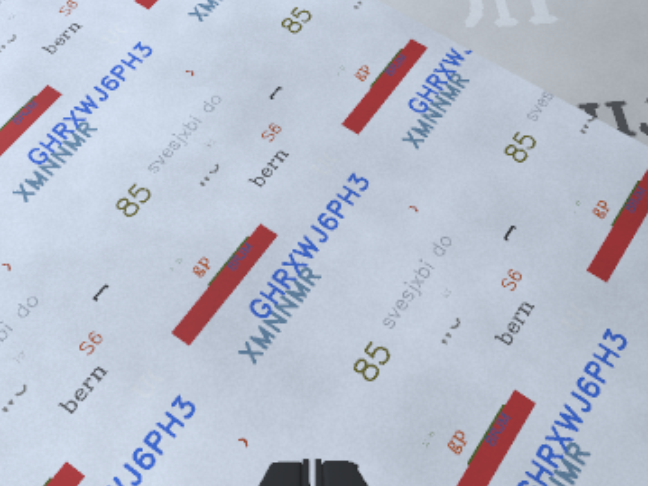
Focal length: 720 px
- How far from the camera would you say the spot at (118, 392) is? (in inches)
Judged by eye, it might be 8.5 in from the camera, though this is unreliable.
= 7
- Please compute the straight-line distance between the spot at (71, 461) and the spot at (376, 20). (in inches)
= 6.4
